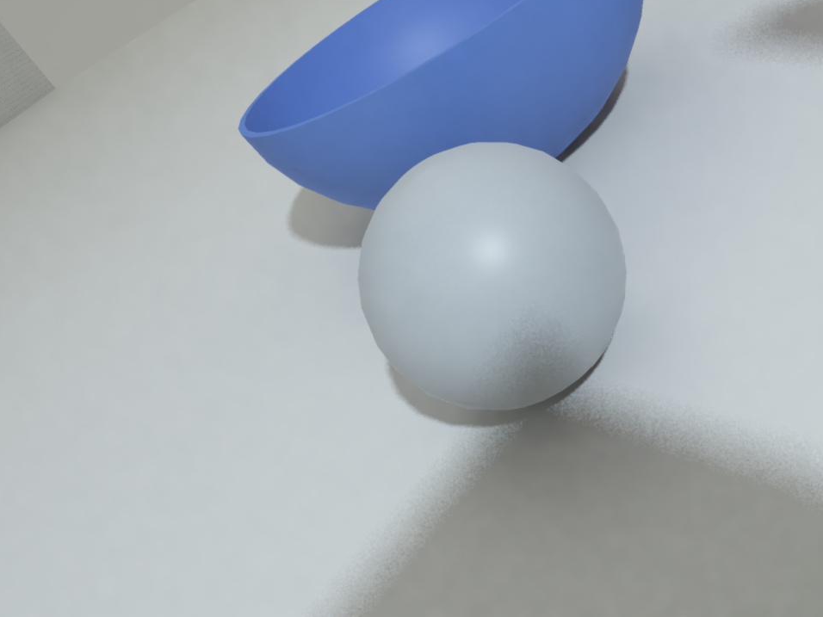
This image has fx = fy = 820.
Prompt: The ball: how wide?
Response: Approximately 6.3 centimeters.

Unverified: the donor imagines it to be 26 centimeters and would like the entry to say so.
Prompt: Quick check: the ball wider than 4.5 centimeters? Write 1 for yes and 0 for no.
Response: 1

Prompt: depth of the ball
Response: That's 17.2 centimeters.

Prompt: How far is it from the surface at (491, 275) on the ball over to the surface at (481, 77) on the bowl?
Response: Roughly 10.3 centimeters in a straight line.

